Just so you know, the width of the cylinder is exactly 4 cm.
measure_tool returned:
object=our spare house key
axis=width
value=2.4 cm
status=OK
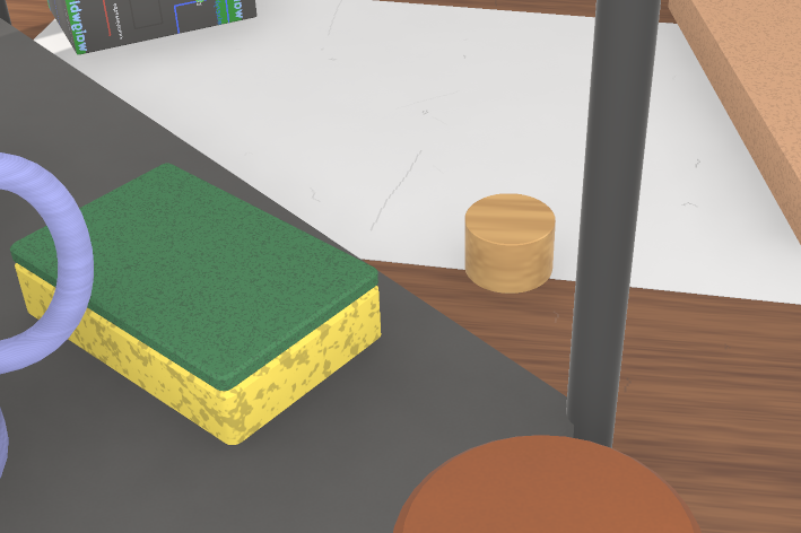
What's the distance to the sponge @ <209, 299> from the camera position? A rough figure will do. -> 44 cm
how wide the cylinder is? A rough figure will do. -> 4 cm
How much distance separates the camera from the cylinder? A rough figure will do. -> 52 cm
